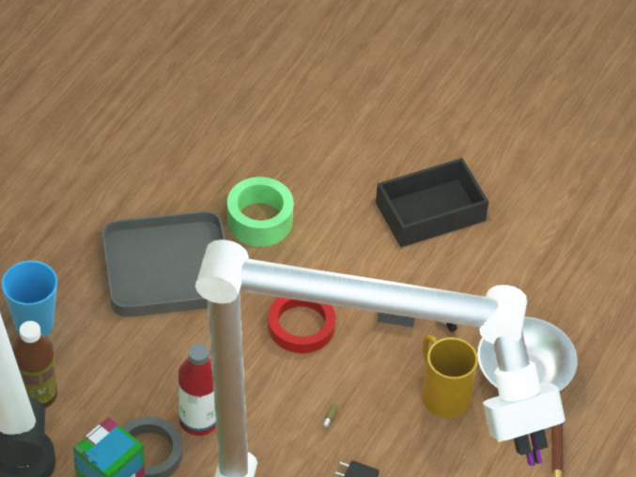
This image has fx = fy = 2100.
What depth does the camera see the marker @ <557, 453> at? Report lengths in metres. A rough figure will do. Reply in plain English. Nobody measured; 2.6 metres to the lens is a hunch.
The distance from the camera to the marker @ <557, 453> is 3.2 metres.
